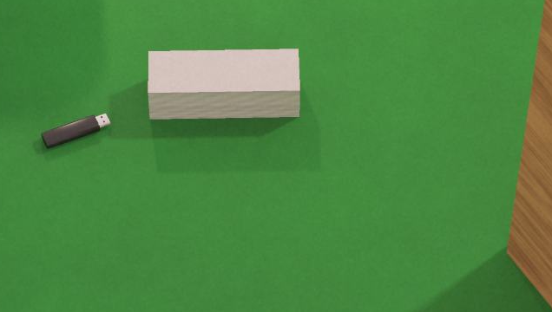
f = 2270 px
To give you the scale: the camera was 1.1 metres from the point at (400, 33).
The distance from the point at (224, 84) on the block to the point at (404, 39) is 0.1 metres.
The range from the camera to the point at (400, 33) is 1.1 metres.
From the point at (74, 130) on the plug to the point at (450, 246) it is 0.2 metres.
